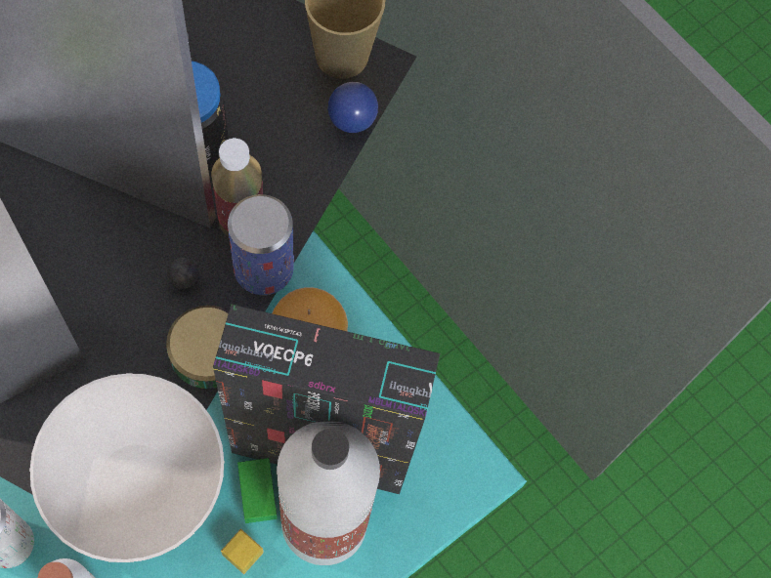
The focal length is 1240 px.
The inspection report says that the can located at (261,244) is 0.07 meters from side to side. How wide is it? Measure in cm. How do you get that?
Physical span: about 7.0 cm (from the question)
So the width is 7.0 cm.
